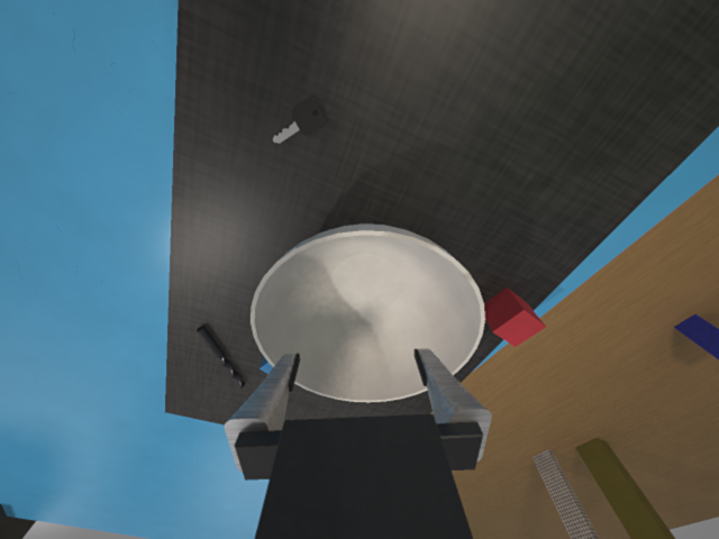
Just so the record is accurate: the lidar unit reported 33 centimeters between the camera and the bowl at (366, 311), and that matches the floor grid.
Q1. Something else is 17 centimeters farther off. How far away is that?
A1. That comes to 50 centimeters.

